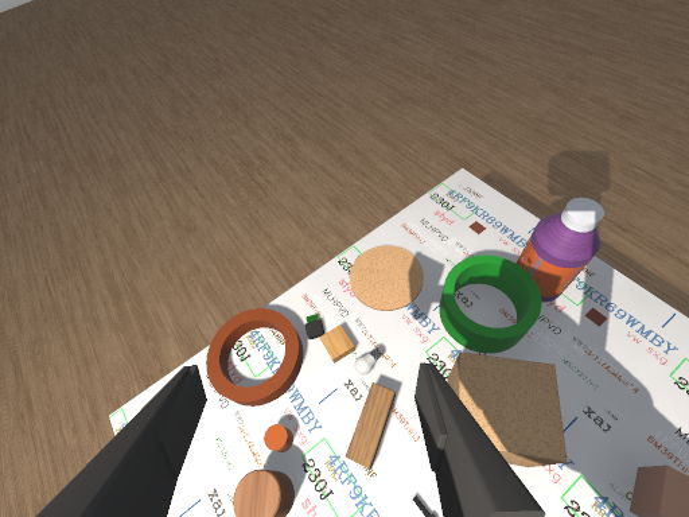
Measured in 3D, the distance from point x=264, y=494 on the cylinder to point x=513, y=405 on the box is 21.8 cm.
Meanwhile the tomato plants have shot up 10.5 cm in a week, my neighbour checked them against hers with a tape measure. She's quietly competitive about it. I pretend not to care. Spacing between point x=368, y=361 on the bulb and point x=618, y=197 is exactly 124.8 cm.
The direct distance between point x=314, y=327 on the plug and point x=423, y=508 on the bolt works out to 19.7 cm.
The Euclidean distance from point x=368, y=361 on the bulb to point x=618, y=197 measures 124.8 cm.
